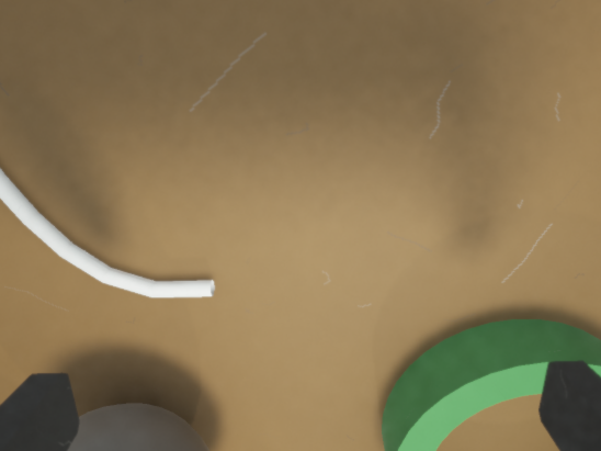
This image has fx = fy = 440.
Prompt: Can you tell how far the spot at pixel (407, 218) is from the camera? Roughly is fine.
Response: Measured from the camera, the spot at pixel (407, 218) is 6 in away.

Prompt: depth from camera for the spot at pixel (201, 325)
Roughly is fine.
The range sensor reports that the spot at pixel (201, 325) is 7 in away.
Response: The depth at the spot at pixel (201, 325) is 7 in.

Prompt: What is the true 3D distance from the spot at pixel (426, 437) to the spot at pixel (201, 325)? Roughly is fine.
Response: The direct distance between the spot at pixel (426, 437) and the spot at pixel (201, 325) works out to 4 in.

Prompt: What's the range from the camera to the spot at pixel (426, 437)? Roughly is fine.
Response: Along the camera's viewing axis, the spot at pixel (426, 437) is 6 in out.

